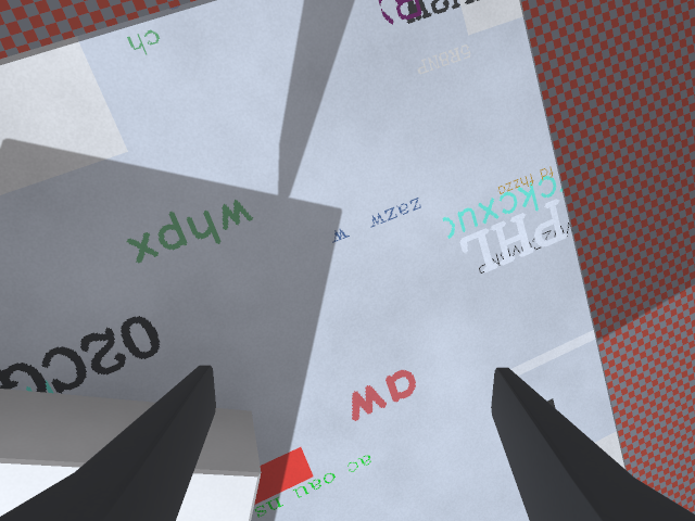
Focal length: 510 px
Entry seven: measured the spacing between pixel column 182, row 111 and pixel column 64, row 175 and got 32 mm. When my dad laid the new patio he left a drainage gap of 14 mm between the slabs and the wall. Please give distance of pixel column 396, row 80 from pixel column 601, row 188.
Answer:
947 mm
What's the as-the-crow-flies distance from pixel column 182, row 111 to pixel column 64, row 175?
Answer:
32 mm
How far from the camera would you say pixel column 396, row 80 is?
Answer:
139 mm
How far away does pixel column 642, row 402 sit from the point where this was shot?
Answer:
1086 mm
